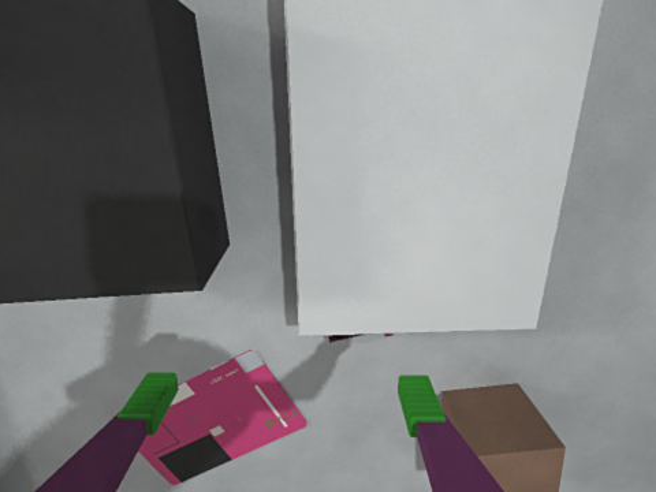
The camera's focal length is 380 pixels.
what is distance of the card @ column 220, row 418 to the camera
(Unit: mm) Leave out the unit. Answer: 194
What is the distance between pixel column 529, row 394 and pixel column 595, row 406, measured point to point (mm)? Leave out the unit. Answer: 38
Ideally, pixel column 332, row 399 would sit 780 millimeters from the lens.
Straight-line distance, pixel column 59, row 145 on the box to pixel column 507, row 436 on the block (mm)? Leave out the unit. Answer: 196
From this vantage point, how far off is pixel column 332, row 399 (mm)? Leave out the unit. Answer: 193
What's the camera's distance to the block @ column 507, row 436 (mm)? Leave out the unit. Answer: 165
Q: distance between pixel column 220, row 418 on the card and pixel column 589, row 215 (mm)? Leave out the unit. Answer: 197
